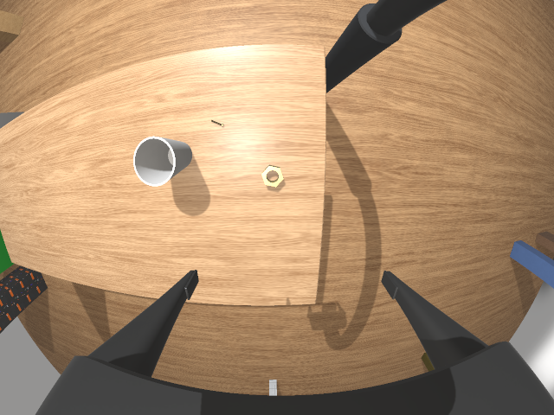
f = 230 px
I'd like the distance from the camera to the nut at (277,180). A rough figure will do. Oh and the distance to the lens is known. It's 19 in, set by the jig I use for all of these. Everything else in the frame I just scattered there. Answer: 19 in.
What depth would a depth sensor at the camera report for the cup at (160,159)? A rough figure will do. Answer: Around 18 in.
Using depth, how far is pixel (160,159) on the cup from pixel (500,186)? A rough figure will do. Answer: Around 111 in.
